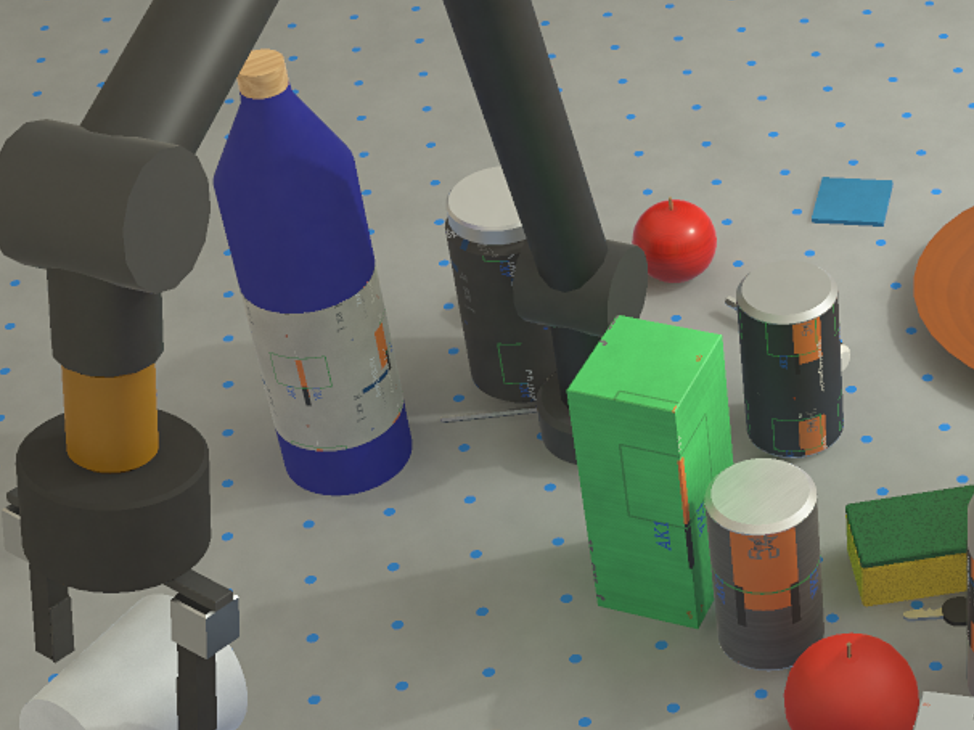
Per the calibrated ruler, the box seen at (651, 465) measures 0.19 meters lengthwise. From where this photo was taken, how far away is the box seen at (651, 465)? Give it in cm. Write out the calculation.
Actual size: about 19.0 cm (from the question)
Endpoints: (641, 320), (667, 621)
Size in the image = sqrt((667 - 641)^2 + (621 - 320)^2) = 302 px
Focal length: about 2390 px
Distance from the camera = focal length * actual size / size in the image = 2390 * 19.0 / 302 = 150.4 cm
